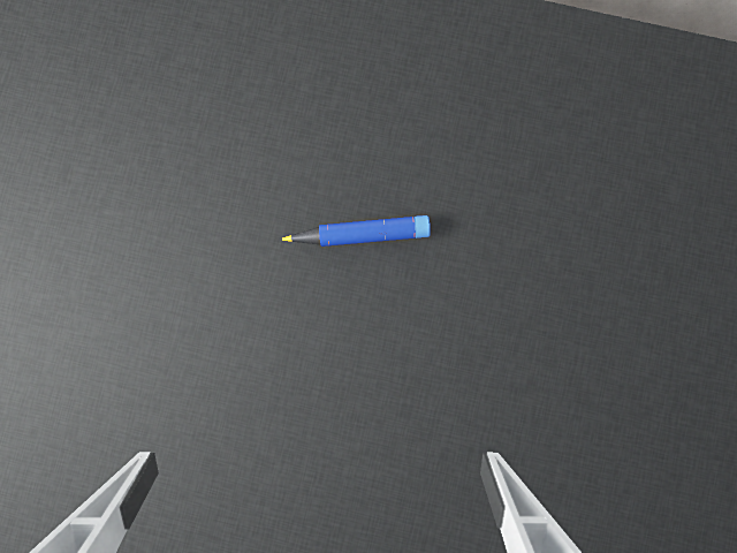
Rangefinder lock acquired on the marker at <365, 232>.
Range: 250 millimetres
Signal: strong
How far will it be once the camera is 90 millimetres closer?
160 millimetres
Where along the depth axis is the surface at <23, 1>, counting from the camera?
275 millimetres
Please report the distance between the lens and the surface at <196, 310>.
261 millimetres
